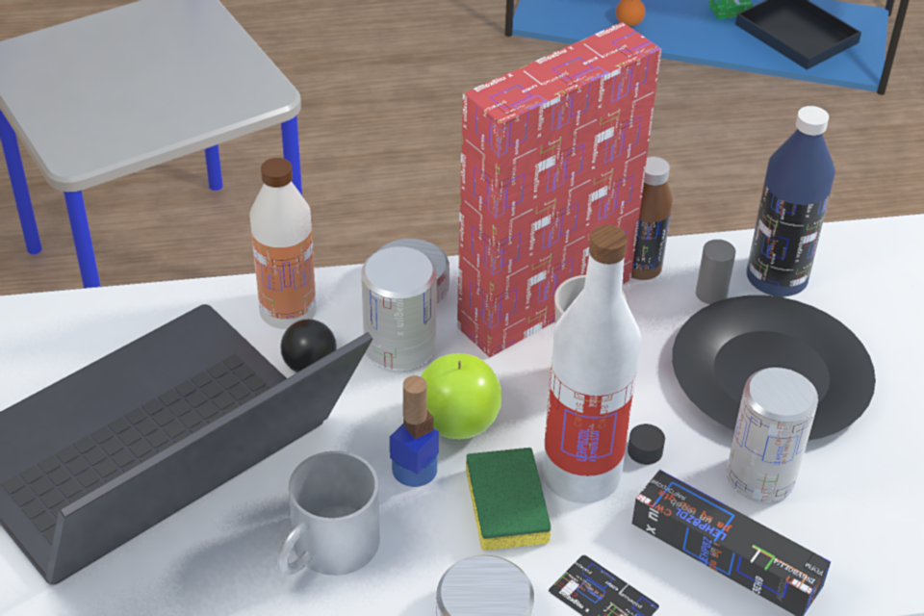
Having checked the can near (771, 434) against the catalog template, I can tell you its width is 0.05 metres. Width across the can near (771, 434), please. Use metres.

0.05 metres

